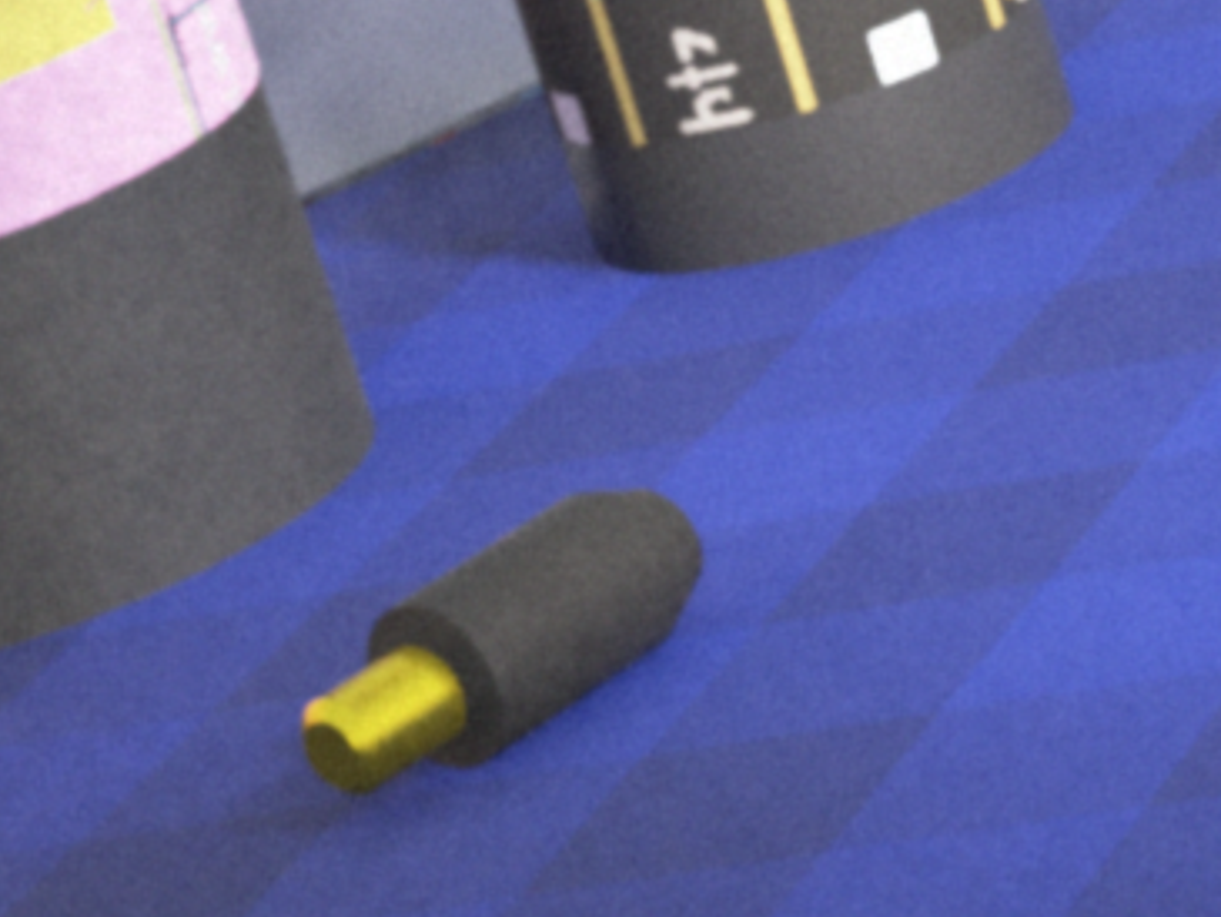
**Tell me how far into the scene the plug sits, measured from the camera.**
0.67 m.

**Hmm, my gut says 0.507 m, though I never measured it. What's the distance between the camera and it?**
0.67 m.

